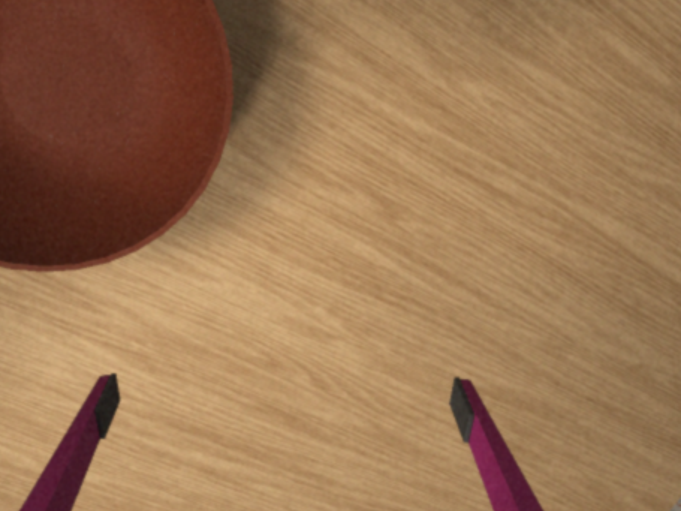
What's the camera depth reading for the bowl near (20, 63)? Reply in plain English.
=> The camera is 0.243 m from the bowl near (20, 63).
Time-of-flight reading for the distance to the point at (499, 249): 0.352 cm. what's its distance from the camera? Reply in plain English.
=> That 0.352 cm doesn't fit this picture. I'd estimate 0.352 m.
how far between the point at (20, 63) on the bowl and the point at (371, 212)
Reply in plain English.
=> The distance is about 0.214 m.
